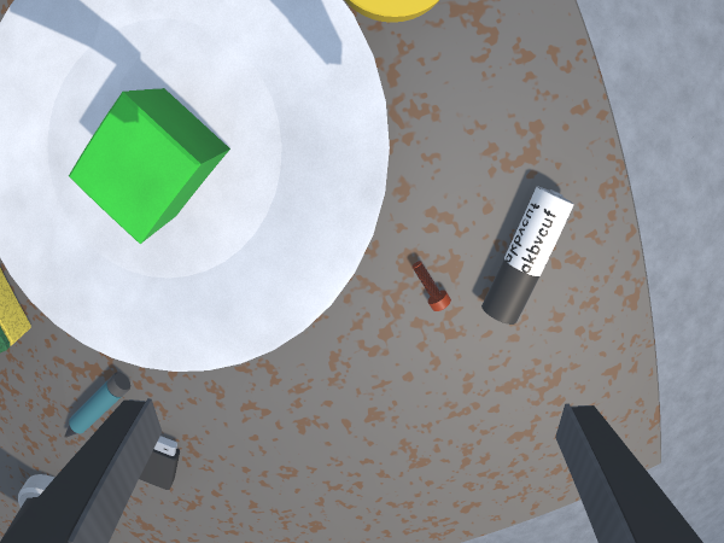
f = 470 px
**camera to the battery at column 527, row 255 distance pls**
8.7 inches.

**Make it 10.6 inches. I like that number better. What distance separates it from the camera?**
8.7 inches.

